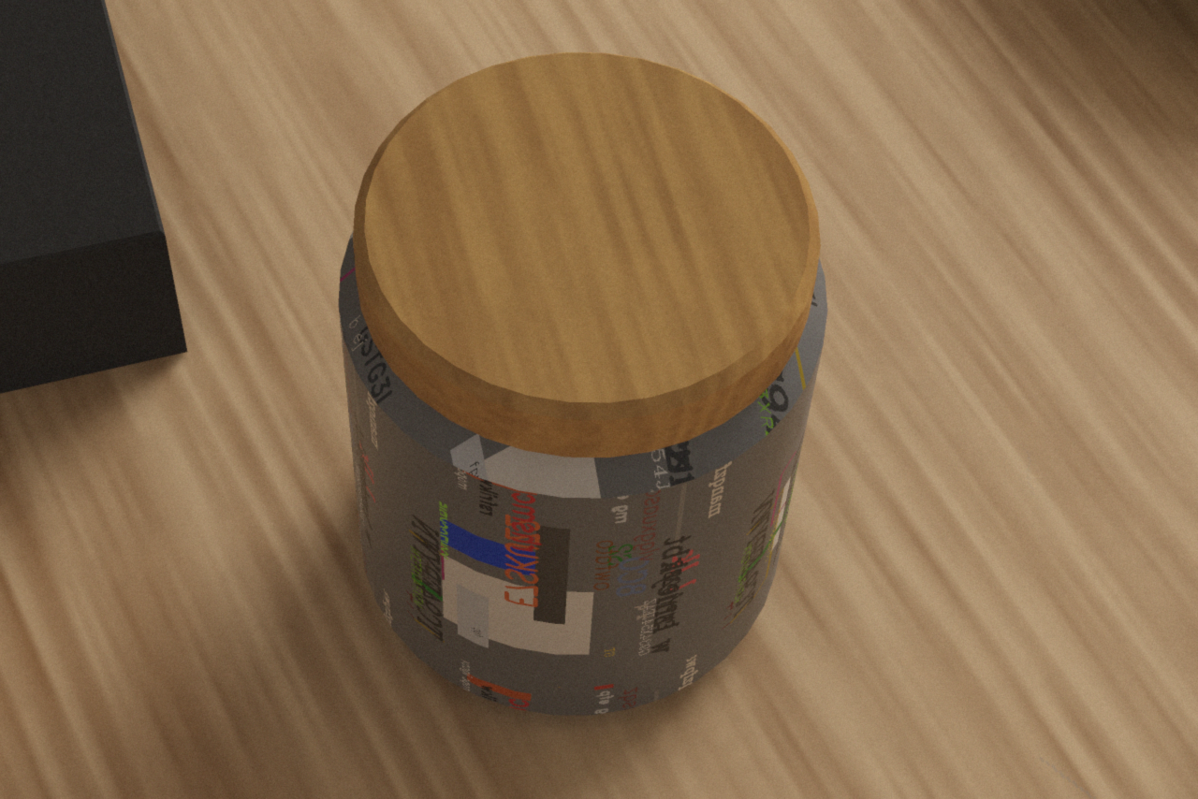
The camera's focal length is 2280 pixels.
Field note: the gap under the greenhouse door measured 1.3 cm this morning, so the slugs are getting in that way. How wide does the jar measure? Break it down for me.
Distance ≈ 39.2 cm
Opposite edges: (348, 405), (819, 361)
Size in the image = sqrt((819 - 348)^2 + (405 - 361)^2) = 473 px
True size = distance * size in the image / focal length = 39.2 * 473 / 2280 = 8.1 cm
